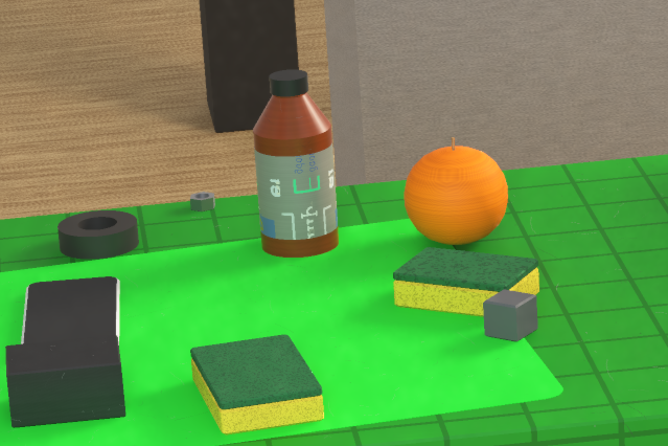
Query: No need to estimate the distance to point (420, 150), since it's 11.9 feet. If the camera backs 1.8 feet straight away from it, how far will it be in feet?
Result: 13.7 feet.
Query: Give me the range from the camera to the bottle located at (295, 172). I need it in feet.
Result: Approximately 8.3 feet.
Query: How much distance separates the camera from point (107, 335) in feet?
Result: Approximately 7.8 feet.
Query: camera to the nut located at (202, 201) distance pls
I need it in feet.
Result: Approximately 8.8 feet.
